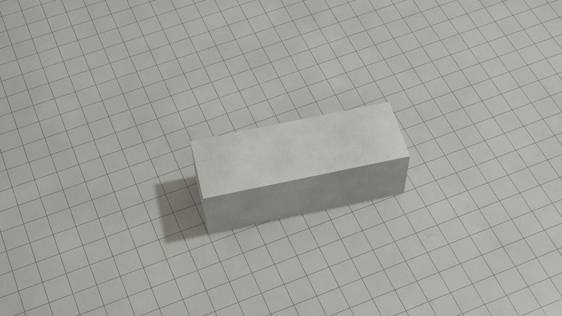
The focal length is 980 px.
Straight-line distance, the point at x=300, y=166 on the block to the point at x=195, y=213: 0.089 m.
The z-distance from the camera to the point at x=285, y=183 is 0.668 m.
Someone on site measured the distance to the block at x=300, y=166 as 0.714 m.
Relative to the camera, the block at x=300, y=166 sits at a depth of 0.714 m.
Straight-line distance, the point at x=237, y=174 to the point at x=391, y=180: 0.119 m.
